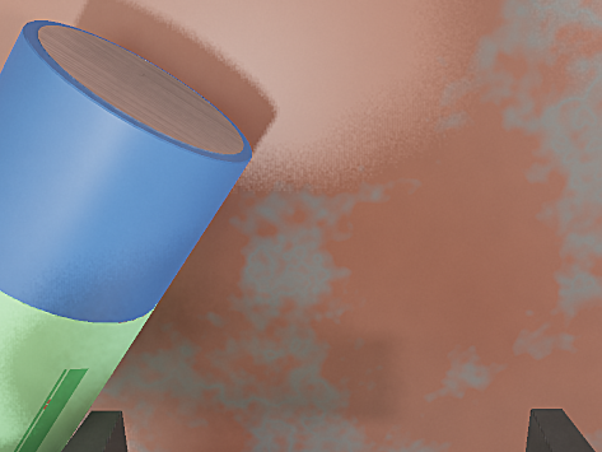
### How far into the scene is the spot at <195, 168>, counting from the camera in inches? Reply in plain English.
It's about 3 inches away.

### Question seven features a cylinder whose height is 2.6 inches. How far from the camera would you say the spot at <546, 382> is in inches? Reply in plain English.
About 4.7 inches.

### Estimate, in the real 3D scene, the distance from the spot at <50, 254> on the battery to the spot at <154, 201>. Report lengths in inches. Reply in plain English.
Somewhere around 0.5 inches.

